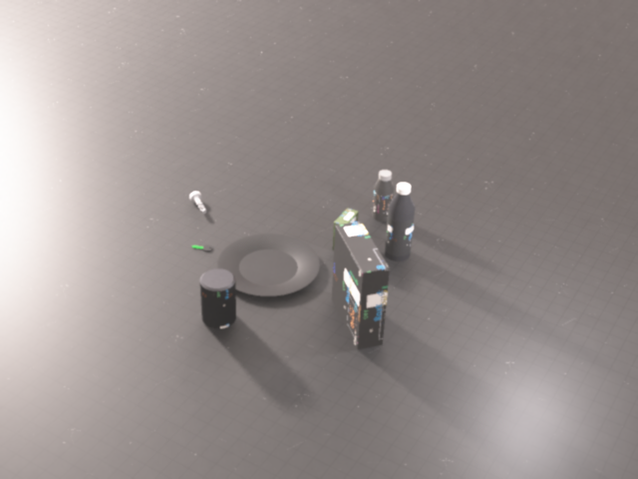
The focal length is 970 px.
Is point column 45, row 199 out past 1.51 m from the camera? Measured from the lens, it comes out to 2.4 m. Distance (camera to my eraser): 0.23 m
Yes.
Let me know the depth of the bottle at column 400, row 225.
2.18 m.
